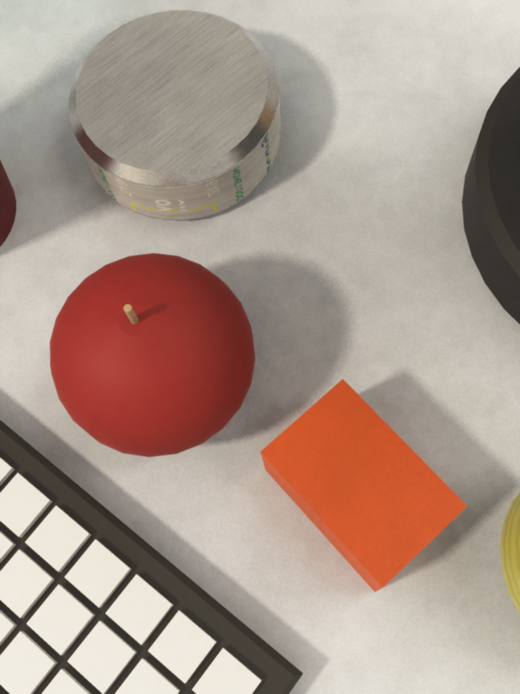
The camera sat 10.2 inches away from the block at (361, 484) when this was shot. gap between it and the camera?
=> 10.2 inches.
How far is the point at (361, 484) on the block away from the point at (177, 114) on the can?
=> Roughly 6.3 inches.
